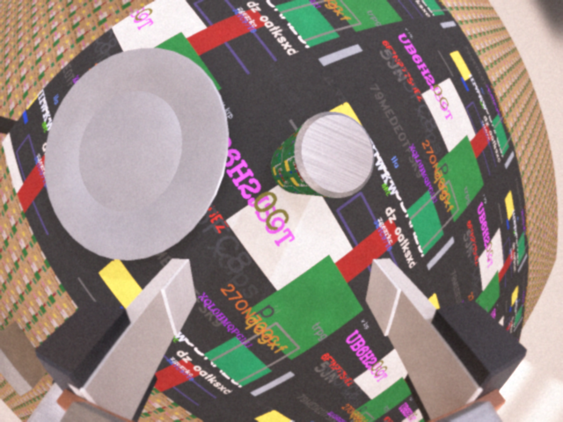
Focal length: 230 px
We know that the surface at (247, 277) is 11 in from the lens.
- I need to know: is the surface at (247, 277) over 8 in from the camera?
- yes
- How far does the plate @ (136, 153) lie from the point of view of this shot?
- roughly 9 in
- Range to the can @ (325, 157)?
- roughly 6 in
